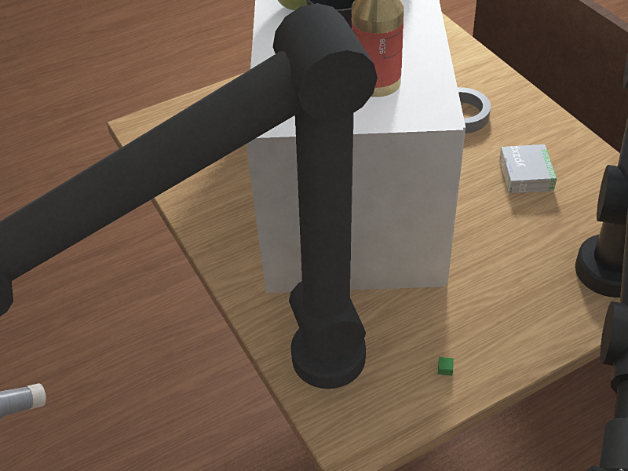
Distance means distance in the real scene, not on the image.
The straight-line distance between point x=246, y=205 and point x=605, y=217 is 573 millimeters.
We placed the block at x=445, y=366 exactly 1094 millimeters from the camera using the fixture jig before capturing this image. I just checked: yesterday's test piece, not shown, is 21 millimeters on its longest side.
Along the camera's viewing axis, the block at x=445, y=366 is 1094 millimeters out.
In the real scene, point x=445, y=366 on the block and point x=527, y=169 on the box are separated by 395 millimeters, point to point.
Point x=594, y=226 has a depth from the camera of 1271 millimeters.
